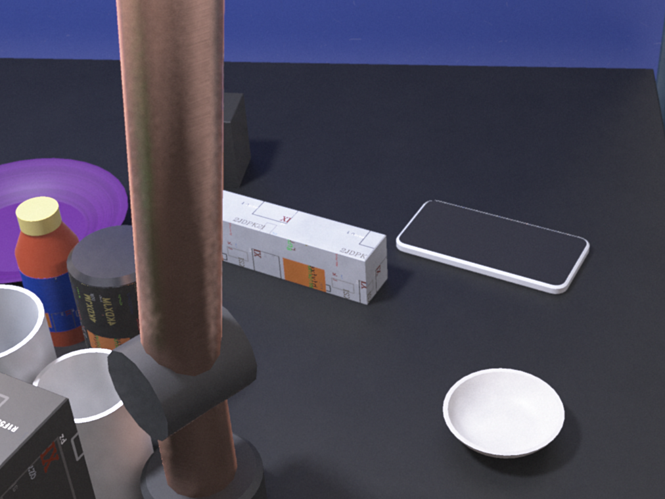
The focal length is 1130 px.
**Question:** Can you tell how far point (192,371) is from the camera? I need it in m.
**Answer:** 0.63 m

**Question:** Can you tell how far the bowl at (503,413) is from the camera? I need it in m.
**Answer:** 0.782 m

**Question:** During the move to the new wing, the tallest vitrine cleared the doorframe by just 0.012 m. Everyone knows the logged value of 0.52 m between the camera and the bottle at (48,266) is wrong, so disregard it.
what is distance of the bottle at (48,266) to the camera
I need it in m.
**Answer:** 0.821 m

